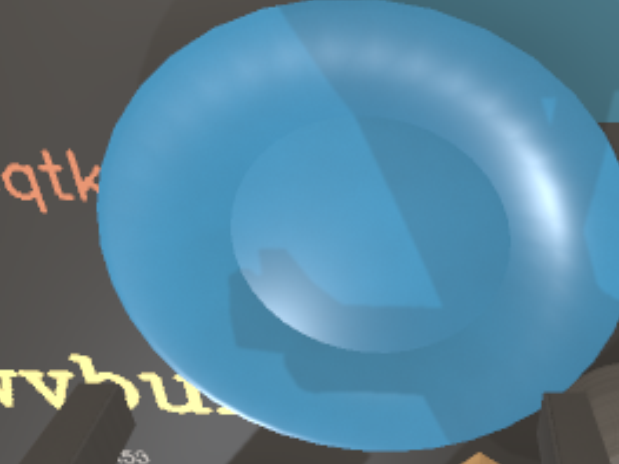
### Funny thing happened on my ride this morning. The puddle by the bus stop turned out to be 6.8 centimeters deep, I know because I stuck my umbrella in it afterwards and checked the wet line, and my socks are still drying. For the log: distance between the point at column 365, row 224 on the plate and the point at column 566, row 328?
Roughly 7.2 centimeters

